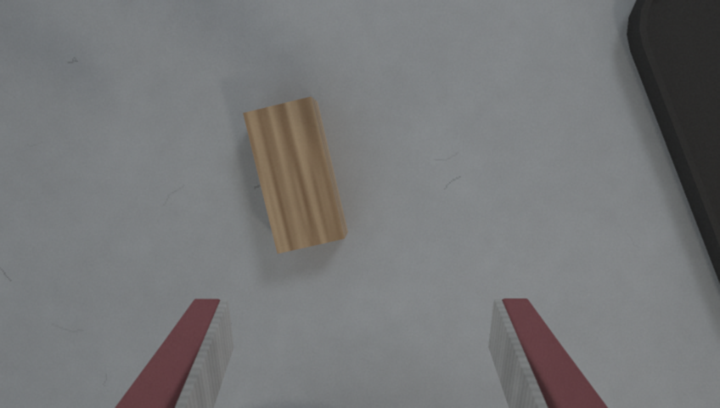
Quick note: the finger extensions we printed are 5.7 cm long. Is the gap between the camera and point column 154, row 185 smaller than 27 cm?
yes
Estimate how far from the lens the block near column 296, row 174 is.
20 cm
